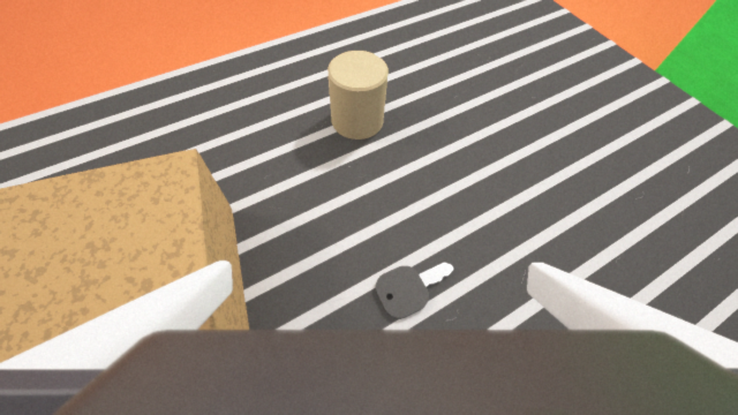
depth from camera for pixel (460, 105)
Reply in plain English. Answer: Looks like 28.6 centimeters.
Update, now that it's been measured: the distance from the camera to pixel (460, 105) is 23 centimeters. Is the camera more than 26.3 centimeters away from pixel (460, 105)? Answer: No.
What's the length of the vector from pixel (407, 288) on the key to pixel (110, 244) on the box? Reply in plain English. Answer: 11.7 centimeters
